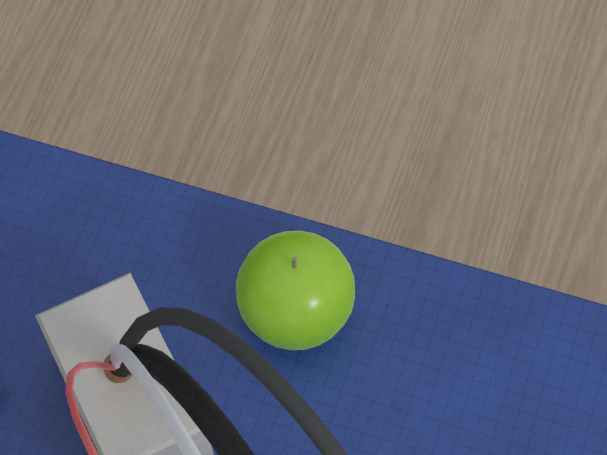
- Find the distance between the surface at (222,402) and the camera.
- approximately 84.2 centimeters
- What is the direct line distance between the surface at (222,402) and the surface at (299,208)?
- approximately 87.7 centimeters
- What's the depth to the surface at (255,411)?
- approximately 83.9 centimeters
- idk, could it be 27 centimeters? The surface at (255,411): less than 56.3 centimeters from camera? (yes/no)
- no
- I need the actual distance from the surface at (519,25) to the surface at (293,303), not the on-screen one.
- approximately 109.3 centimeters
